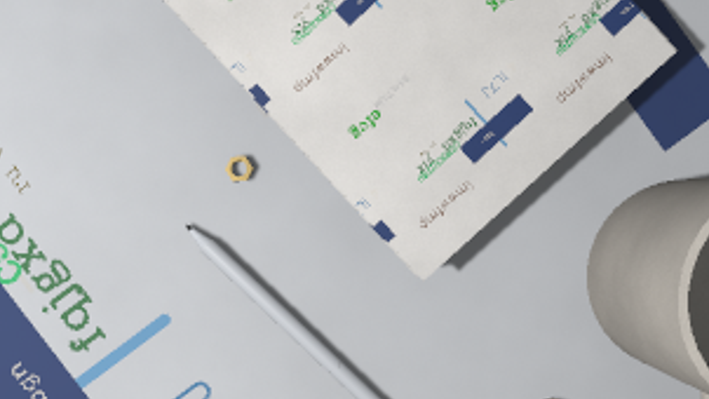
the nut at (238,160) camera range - 39.6 cm
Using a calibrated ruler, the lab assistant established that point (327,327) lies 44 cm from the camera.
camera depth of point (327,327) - 44 cm
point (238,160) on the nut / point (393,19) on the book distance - 8.9 cm
